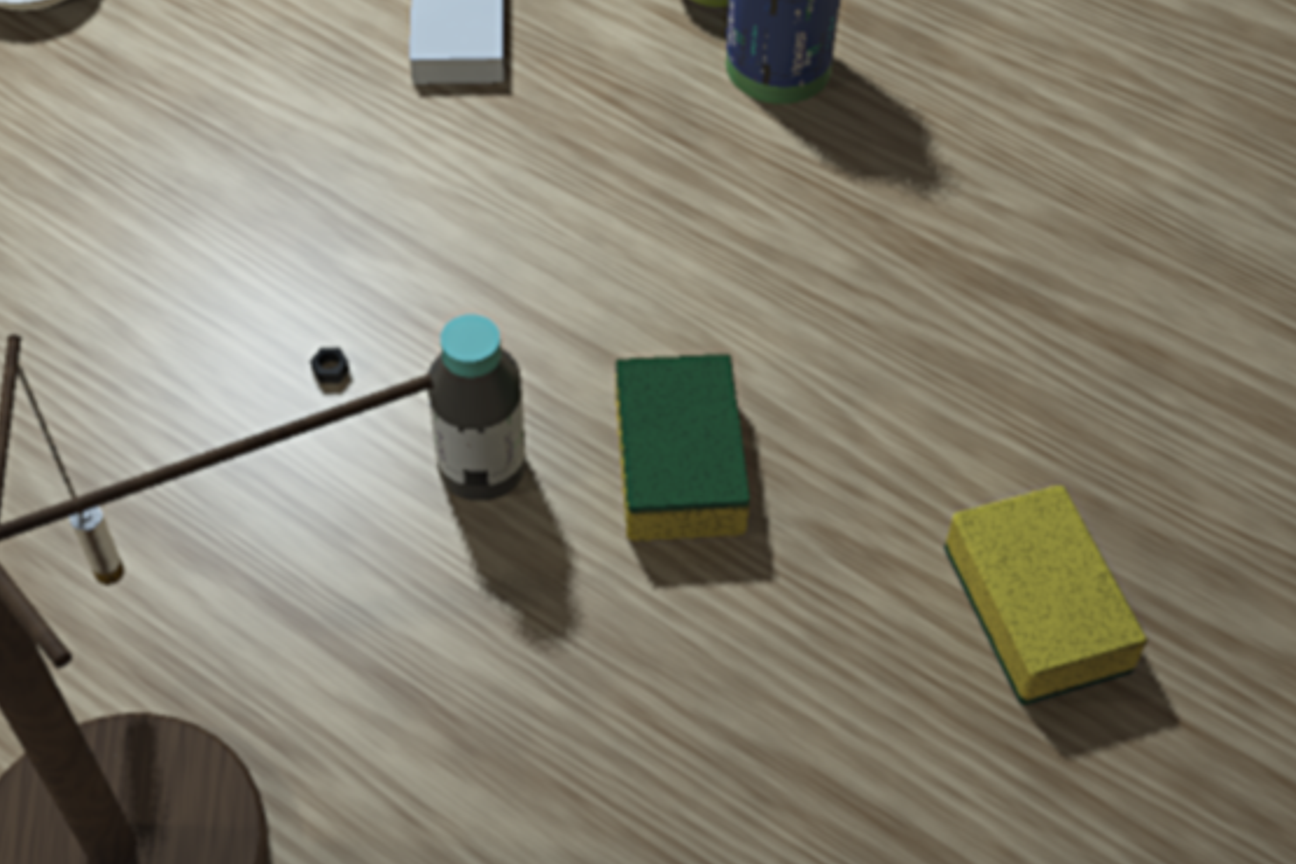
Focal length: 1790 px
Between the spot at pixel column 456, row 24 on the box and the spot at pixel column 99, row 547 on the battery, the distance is 476 mm.
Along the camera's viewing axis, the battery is 823 mm out.
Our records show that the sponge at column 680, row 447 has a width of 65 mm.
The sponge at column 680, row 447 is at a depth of 955 mm.
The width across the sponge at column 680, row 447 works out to 65 mm.
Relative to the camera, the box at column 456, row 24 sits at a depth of 1165 mm.
